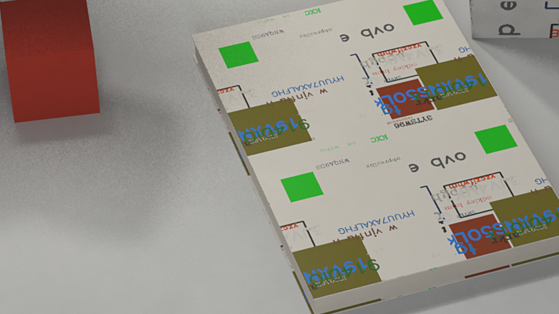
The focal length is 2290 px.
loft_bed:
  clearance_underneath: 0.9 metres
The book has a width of 0.16 metres.
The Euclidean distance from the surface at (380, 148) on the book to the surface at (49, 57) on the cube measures 0.2 metres.
